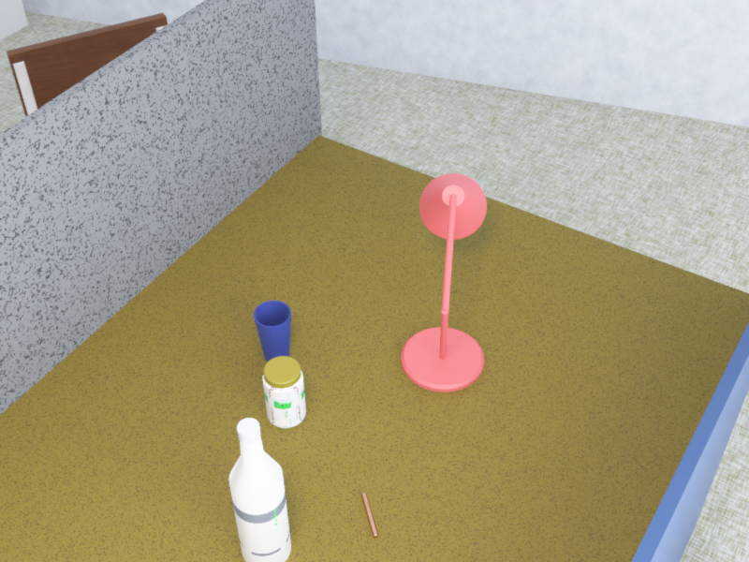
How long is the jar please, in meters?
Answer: 0.13 metres.
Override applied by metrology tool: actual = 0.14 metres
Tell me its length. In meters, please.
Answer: 0.14 metres.
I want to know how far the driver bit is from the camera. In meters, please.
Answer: 1.73 metres.
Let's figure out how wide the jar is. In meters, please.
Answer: 0.07 metres.
